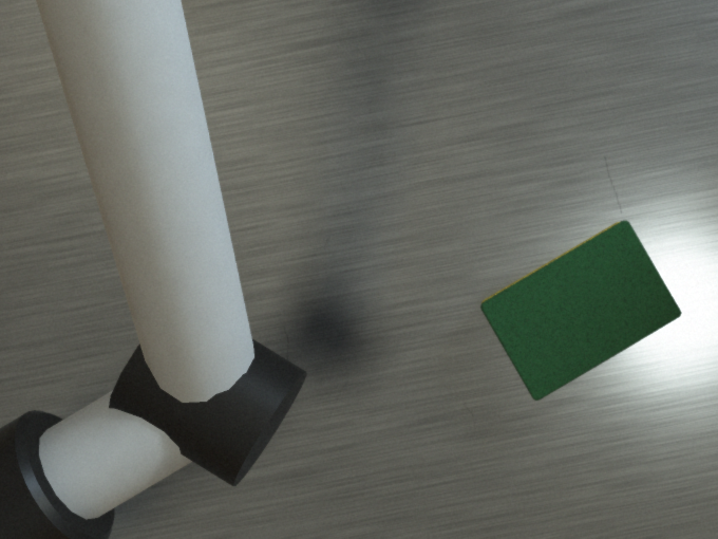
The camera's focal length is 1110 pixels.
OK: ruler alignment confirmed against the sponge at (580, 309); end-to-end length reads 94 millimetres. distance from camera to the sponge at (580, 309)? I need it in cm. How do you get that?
Actual size ≈ 9.4 cm (as stated)
Opposite edges: (507, 352), (653, 266)
Size in the image = sqrt((653 - 507)^2 + (352 - 266)^2) = 169 px
Depth = focal length * actual size / size in the image = 1110 * 9.4 / 169 = 61.7 cm
